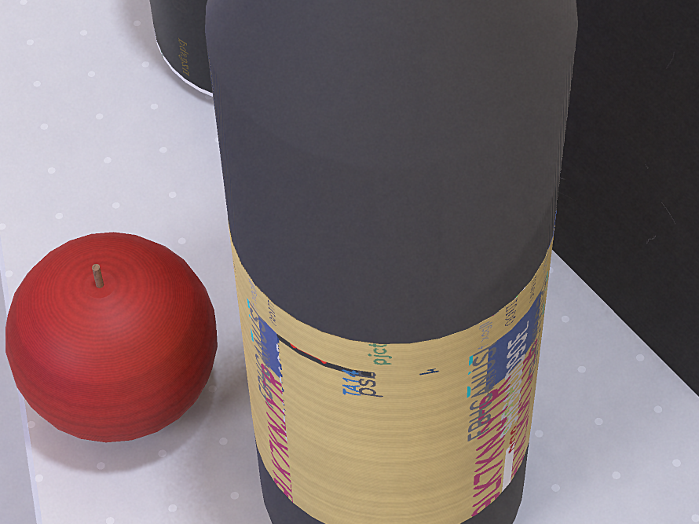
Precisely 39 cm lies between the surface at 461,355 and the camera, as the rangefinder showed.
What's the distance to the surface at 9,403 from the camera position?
109.6 cm
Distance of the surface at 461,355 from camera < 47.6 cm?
yes
